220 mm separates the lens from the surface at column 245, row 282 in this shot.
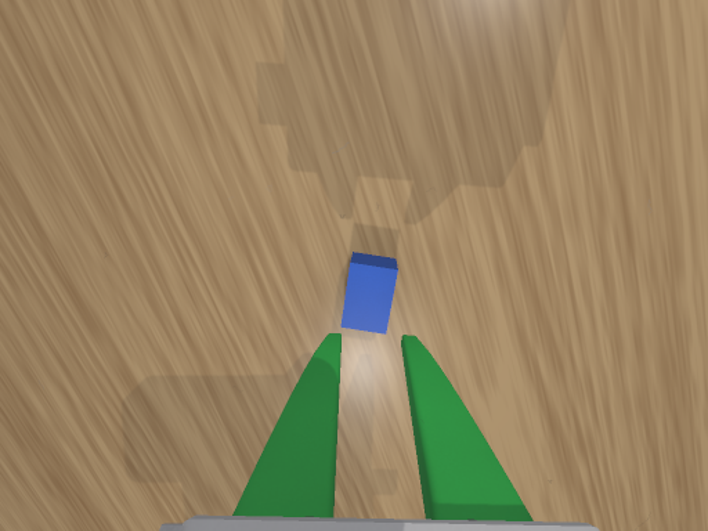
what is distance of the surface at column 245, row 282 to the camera 220 mm.
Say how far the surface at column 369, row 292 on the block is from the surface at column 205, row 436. 160 mm.
